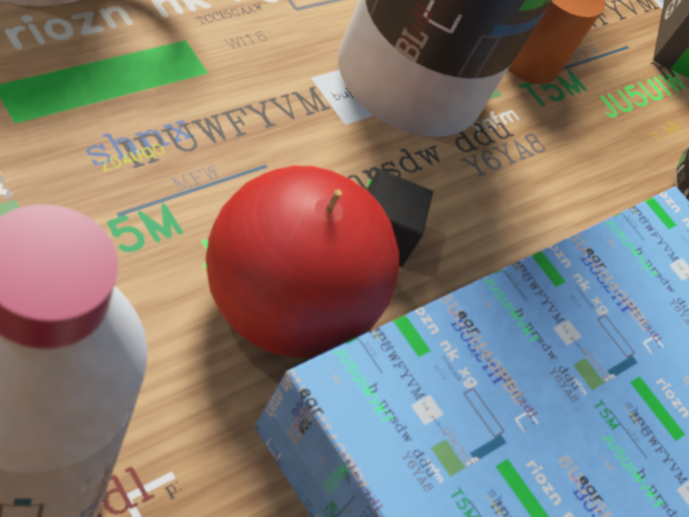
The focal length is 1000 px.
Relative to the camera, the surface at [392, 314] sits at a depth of 41cm.
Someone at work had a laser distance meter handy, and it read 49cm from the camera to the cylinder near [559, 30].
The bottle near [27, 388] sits 23cm from the camera.
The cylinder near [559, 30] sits 49cm from the camera.
